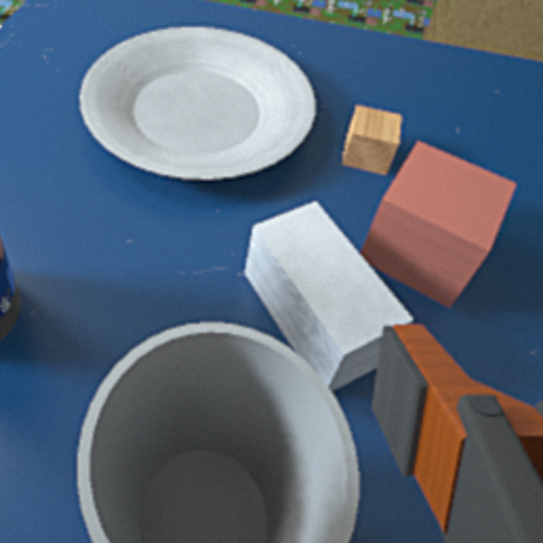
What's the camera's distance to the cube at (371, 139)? The distance between the lens and the cube at (371, 139) is 12.5 inches.
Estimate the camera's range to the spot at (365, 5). The camera sees the spot at (365, 5) at a depth of 85.7 inches.
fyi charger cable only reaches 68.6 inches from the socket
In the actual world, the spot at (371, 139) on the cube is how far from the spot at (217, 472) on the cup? Taking depth into account, the spot at (371, 139) on the cube and the spot at (217, 472) on the cup are 7.3 inches apart.
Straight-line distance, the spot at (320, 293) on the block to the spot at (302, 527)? Between the spot at (320, 293) on the block and the spot at (302, 527), the distance is 3.3 inches.
